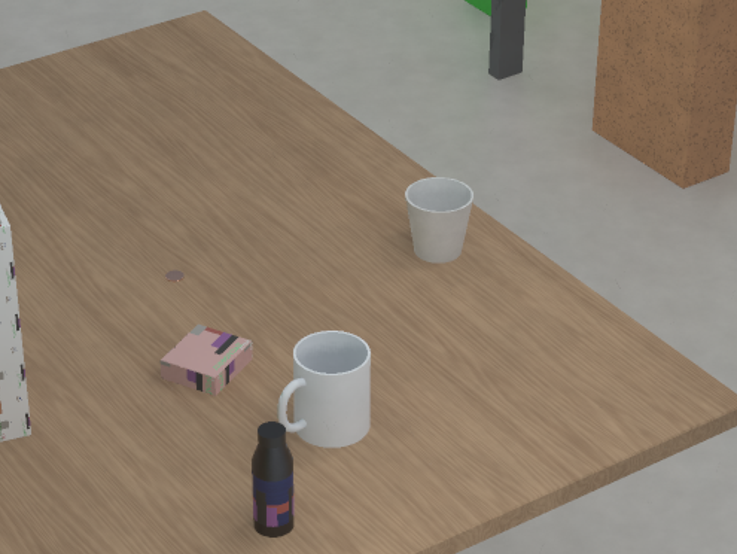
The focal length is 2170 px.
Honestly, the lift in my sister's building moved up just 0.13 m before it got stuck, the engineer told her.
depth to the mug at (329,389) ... 2.4 m.
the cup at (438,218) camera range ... 2.7 m.
